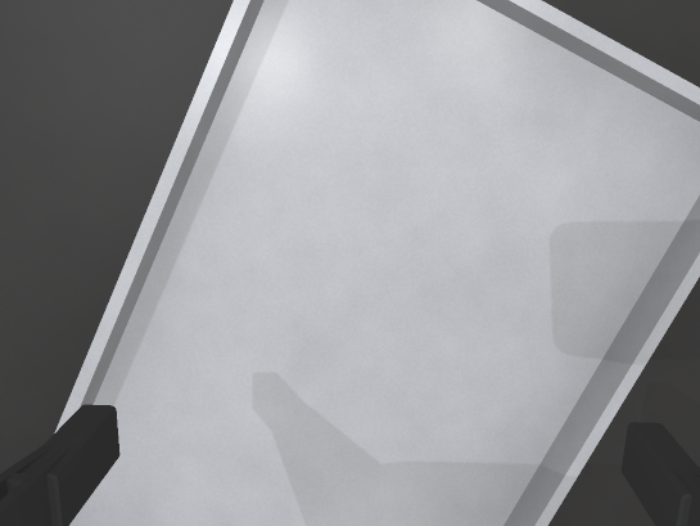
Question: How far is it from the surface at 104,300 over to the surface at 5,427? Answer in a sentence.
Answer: As the crow flies, the surface at 104,300 to the surface at 5,427 is 0.059 m.

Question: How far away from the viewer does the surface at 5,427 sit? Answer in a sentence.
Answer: The surface at 5,427 has a depth from the camera of 0.234 m.

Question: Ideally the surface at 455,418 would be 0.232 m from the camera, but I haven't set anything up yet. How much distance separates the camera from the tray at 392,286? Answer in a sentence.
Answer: Seen from the camera, the tray at 392,286 lies at a depth of 0.219 m.

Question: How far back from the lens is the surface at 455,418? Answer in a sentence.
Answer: The range from the camera to the surface at 455,418 is 0.229 m.

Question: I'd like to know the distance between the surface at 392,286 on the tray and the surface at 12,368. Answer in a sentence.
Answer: Measured point to point, the surface at 392,286 on the tray and the surface at 12,368 are 0.131 m apart.

